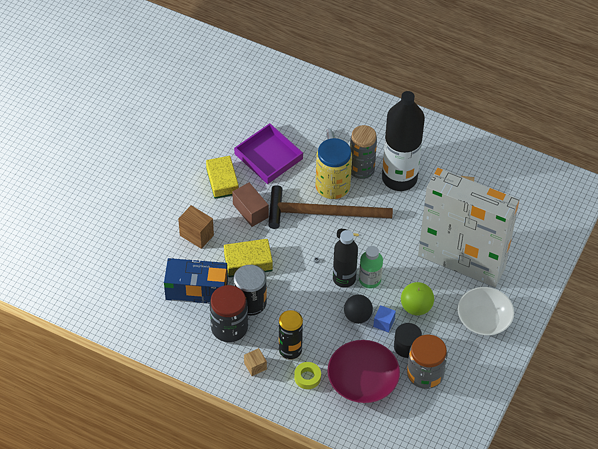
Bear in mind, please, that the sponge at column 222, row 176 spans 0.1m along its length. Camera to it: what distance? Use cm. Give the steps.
Real span ~ 10.0 cm, as given
Opposite edges: (217, 158), (227, 196)
Span in the image = sqrt((227 - 217)**2 + (196 - 158)**2) = 39 px
Focal length ~ 1660 px
Depth = focal length * real span / span in the image = 1660 * 10.0 / 39 = 425.6 cm
